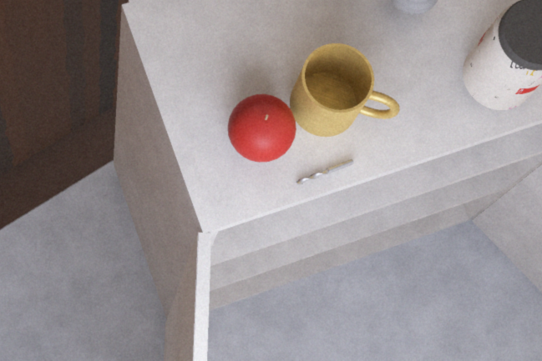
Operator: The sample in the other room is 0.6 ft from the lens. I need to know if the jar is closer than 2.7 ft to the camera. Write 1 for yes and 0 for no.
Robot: 0
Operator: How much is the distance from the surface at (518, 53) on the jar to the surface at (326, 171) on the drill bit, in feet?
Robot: about 0.8 ft
